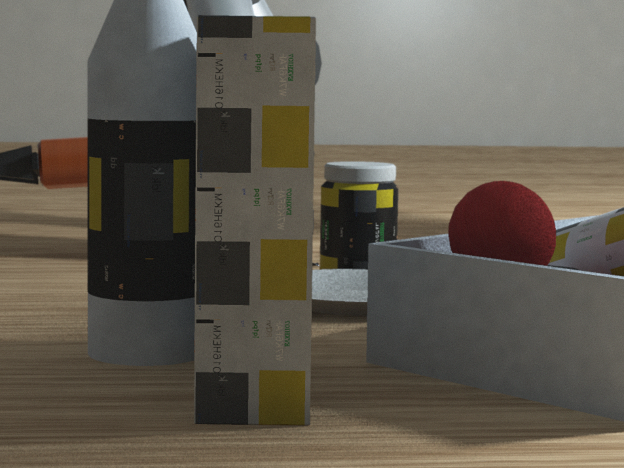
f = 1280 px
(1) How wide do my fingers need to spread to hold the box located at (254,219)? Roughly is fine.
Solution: approximately 2 inches
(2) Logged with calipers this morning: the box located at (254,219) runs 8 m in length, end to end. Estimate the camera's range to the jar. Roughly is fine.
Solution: approximately 43 inches
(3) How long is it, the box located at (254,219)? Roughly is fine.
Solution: 8 m can't be right. It looks like about 8 inches.
